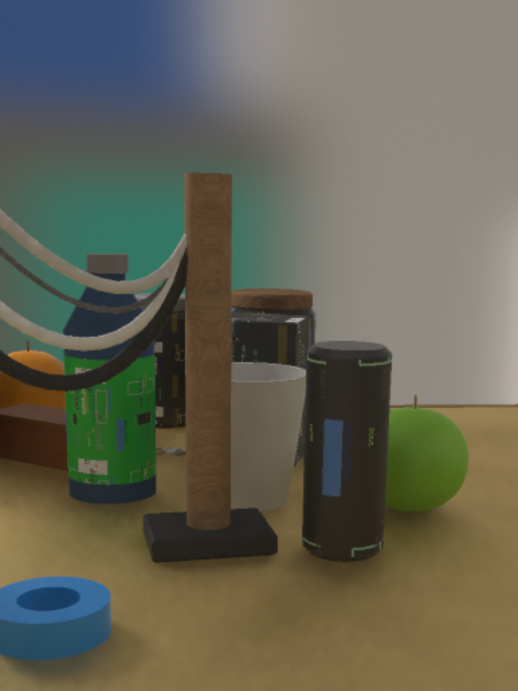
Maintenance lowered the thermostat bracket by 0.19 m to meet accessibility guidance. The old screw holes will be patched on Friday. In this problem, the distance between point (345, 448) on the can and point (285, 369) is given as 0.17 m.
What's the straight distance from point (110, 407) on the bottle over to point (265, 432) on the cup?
Straight line: 0.11 m.
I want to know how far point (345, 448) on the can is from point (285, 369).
You said it's 0.17 m.
